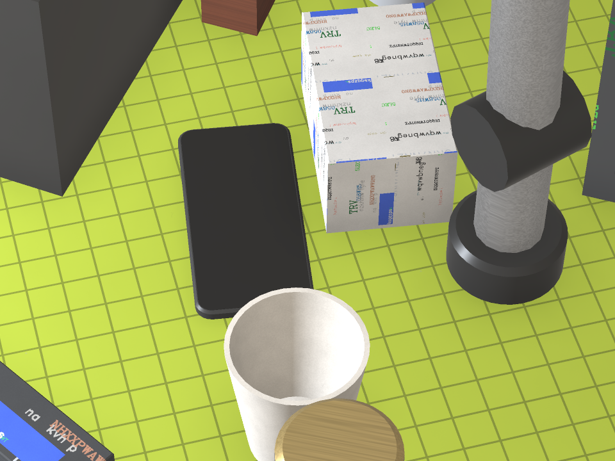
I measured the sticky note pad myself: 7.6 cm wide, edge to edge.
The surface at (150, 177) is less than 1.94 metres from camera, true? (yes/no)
yes
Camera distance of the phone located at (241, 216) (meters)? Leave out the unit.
1.36
